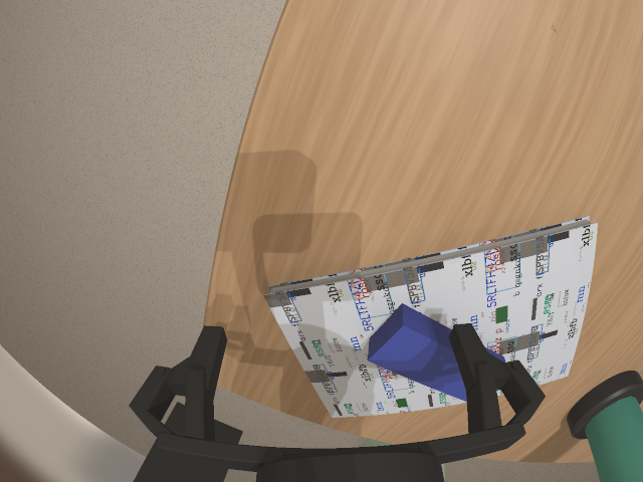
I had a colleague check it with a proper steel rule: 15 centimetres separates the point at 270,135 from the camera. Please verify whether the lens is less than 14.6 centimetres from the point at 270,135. no
